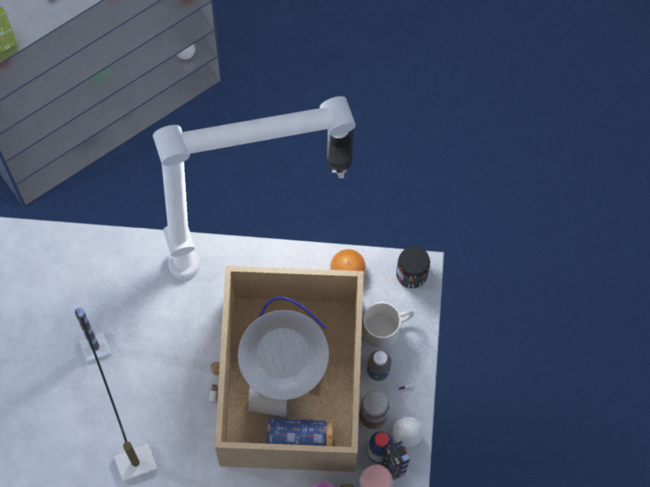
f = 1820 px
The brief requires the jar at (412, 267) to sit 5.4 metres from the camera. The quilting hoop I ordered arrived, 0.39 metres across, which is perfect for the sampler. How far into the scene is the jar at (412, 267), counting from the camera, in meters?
4.07
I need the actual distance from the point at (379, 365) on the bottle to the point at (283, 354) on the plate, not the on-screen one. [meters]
0.22
